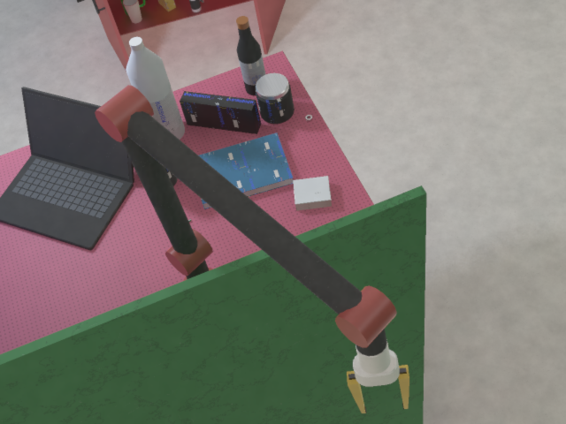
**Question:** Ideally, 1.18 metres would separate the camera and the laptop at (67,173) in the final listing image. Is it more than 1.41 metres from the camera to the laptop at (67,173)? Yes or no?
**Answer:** Yes

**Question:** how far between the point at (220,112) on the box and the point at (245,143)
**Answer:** 0.1 metres

